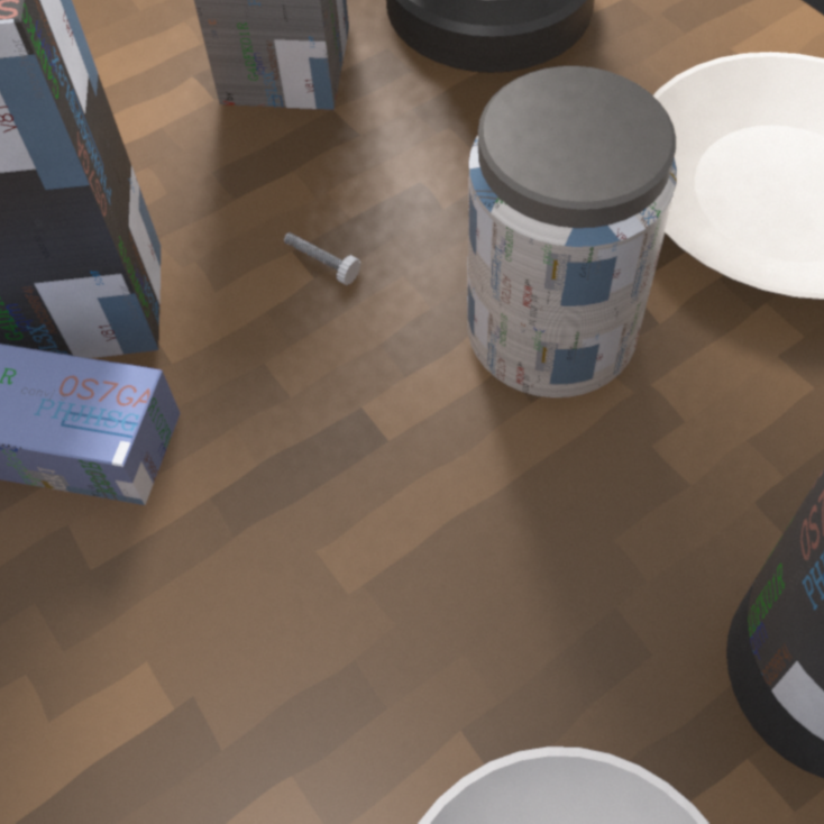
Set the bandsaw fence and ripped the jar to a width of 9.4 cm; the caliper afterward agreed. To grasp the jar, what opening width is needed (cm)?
9.4 cm
